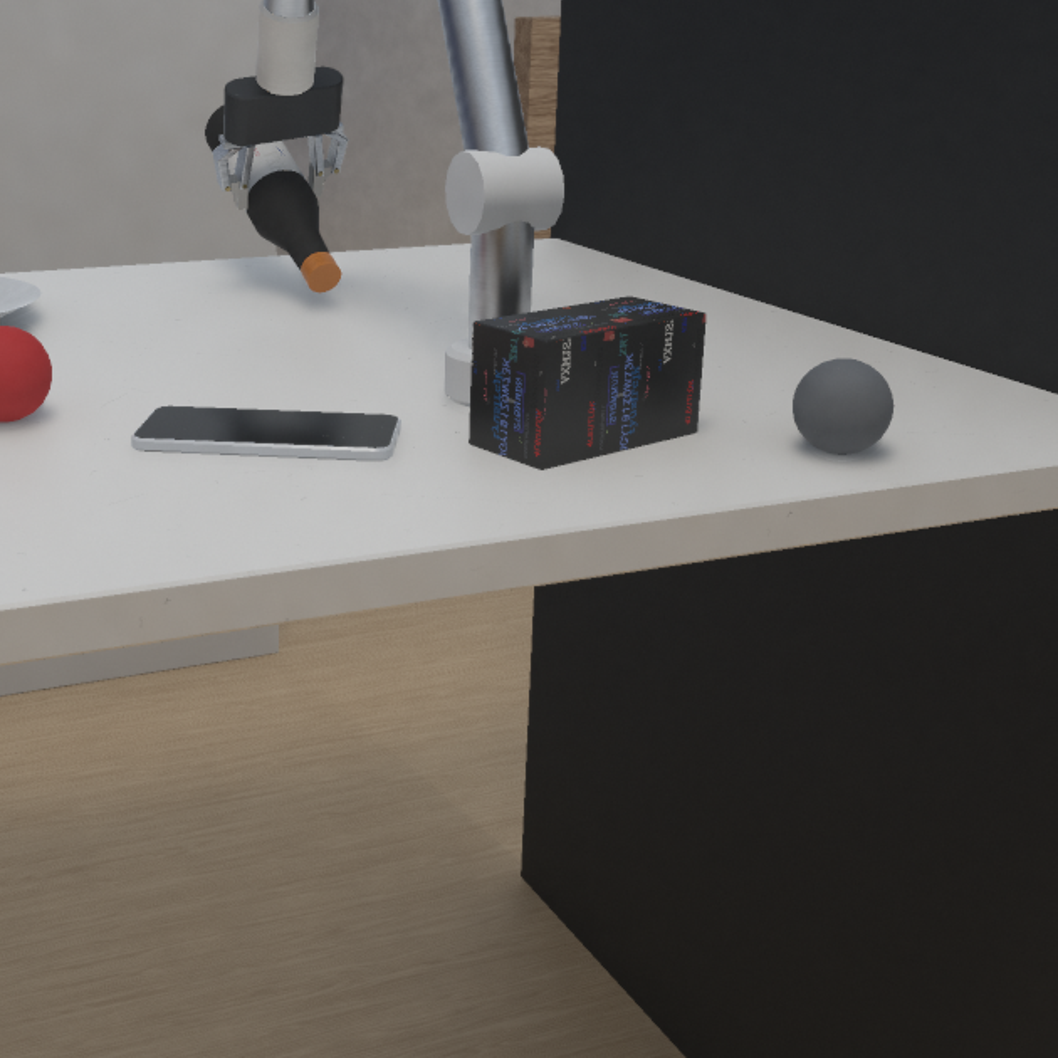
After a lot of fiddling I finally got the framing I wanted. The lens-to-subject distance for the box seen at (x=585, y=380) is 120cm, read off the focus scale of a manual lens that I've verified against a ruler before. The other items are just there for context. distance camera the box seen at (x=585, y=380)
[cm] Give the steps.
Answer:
Distance ≈ 120.0 cm (as stated)
There's nothing to calculate: the depth is 120.0 cm.
